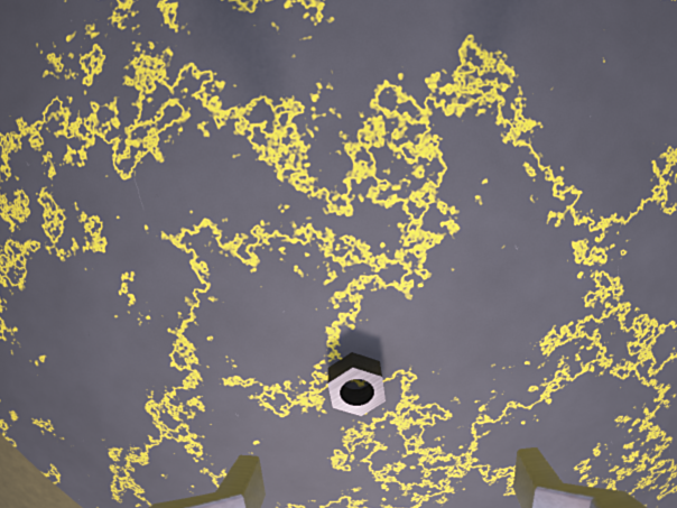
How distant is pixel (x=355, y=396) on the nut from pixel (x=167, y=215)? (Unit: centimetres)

~15.5 centimeters

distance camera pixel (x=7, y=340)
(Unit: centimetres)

~28 centimeters

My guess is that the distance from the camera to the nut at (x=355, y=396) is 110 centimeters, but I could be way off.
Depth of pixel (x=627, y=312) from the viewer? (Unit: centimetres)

~27.1 centimeters

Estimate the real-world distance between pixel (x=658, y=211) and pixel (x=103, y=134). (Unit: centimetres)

~33.3 centimeters

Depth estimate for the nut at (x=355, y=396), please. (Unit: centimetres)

~28.2 centimeters

